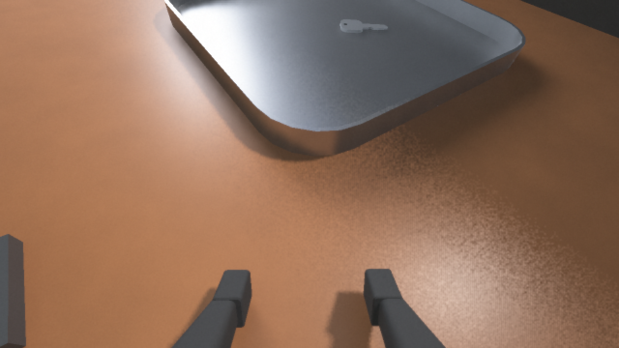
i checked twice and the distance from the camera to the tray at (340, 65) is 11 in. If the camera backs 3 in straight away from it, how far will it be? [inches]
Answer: 14 in
